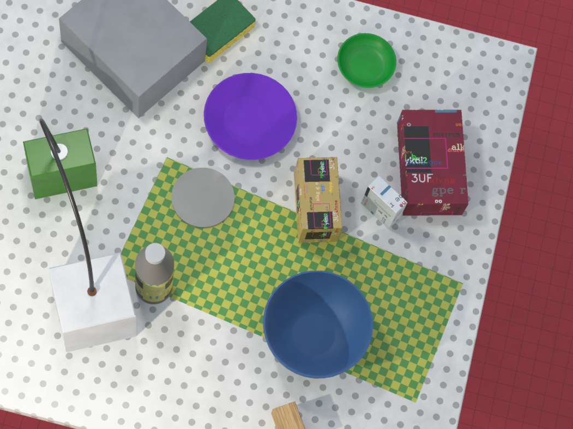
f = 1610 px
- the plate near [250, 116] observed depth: 2.72 m.
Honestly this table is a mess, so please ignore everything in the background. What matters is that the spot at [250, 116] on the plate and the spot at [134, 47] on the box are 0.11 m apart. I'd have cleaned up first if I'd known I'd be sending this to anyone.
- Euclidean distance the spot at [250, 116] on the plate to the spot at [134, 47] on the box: 0.11 m.
